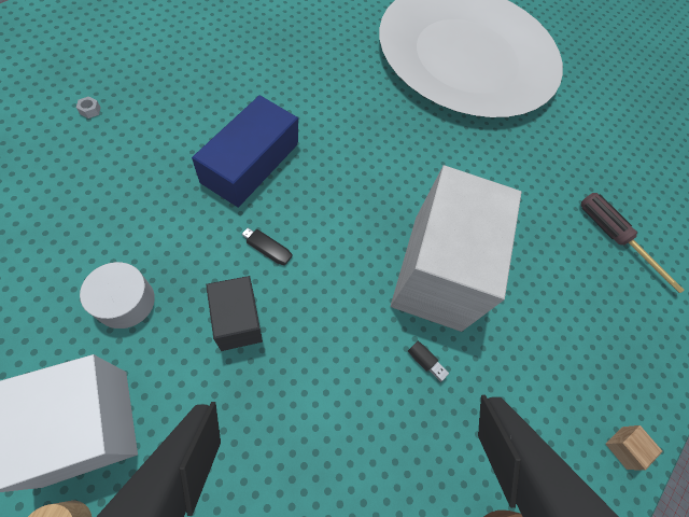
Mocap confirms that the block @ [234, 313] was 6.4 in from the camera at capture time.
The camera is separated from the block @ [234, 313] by 6.4 in.
